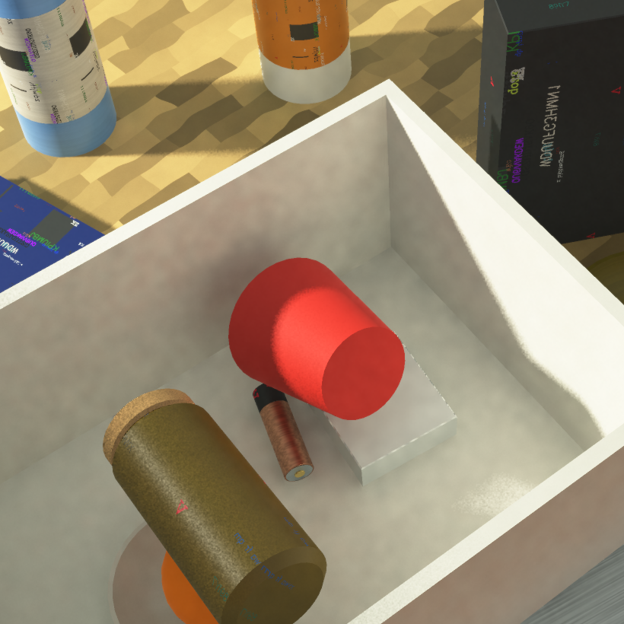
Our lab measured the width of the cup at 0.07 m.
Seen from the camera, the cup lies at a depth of 0.7 m.
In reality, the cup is 0.07 m wide.
